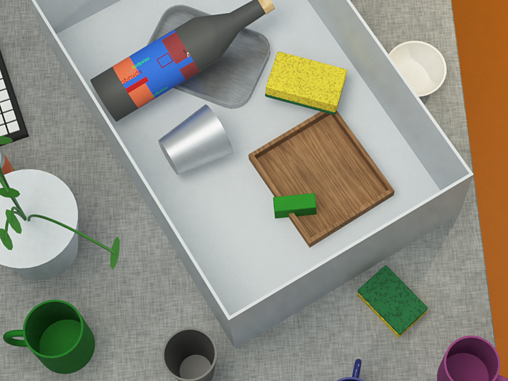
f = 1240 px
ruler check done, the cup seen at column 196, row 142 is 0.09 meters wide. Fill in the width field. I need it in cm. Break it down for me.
Real span = 9.0 cm, as given
There's nothing to calculate: the width is 9.0 cm.
